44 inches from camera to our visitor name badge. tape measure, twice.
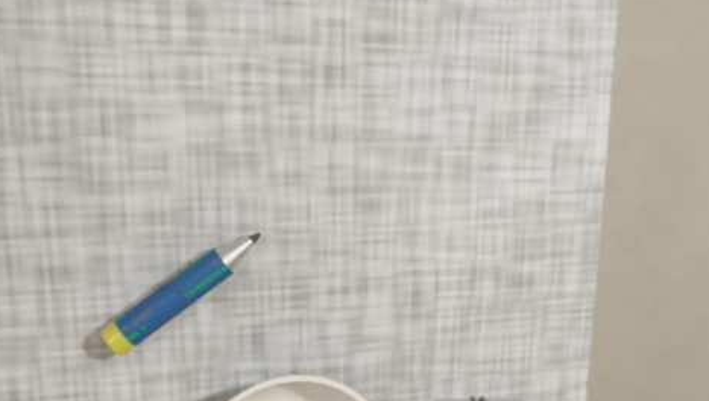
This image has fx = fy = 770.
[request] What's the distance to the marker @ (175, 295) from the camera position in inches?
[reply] 15 inches
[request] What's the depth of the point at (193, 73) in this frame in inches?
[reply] 15 inches
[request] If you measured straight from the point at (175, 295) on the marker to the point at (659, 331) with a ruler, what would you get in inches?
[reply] 41 inches
